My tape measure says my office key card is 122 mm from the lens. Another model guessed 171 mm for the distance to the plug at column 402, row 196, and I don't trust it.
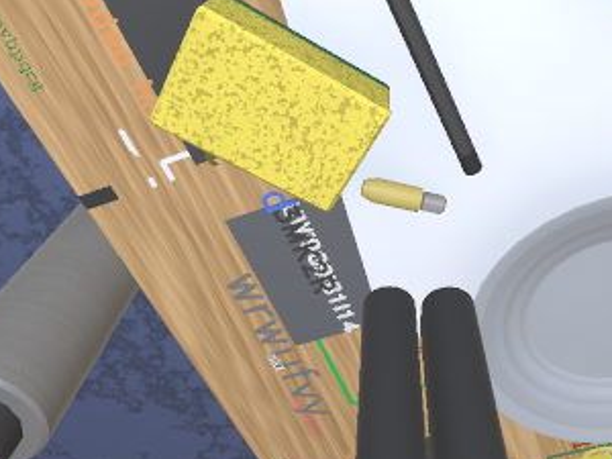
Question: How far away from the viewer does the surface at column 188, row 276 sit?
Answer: The surface at column 188, row 276 sits about 366 mm away.

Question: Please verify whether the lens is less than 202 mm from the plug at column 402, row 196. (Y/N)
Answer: N.

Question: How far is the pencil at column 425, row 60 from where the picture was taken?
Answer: Estimated at 270 mm.

